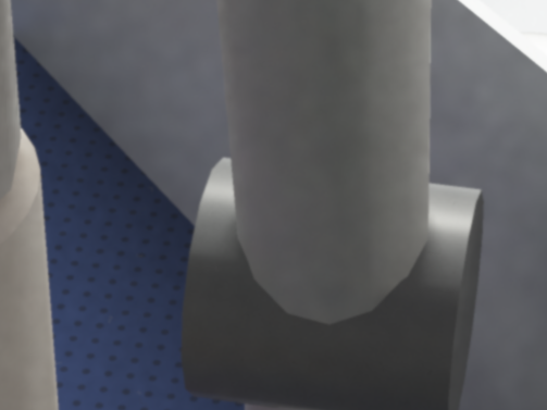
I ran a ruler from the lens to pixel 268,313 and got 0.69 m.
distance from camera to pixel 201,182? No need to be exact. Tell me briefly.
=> Relative to the camera, pixel 201,182 sits at a depth of 1 m.
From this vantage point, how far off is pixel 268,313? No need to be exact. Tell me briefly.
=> The depth of pixel 268,313 is 0.69 m.
